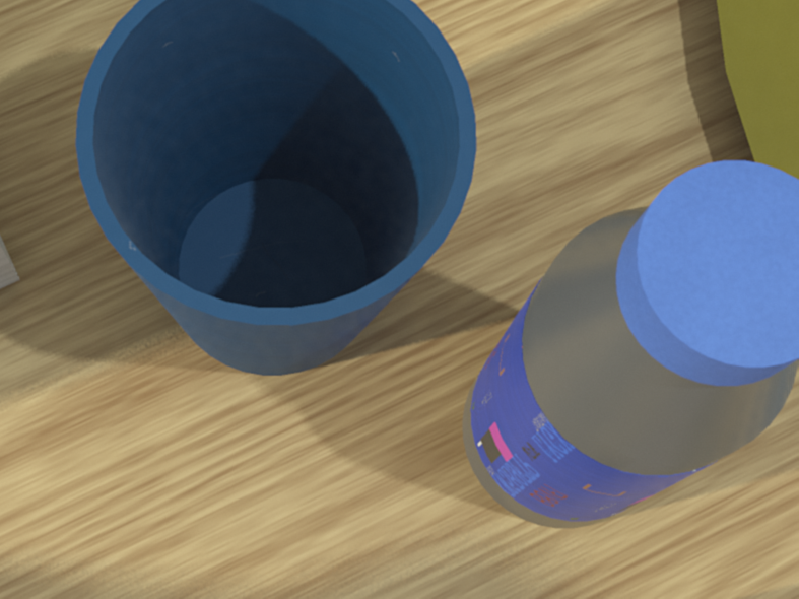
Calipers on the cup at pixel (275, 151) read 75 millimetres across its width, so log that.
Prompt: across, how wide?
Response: 75 millimetres

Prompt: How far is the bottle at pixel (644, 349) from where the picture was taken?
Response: around 239 millimetres

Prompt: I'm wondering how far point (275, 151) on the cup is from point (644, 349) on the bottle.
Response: around 144 millimetres

